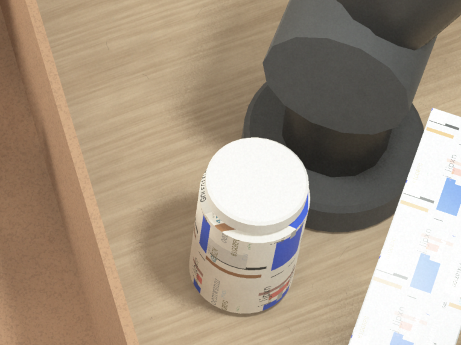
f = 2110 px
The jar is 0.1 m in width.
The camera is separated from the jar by 1.9 m.
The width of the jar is 0.1 m.
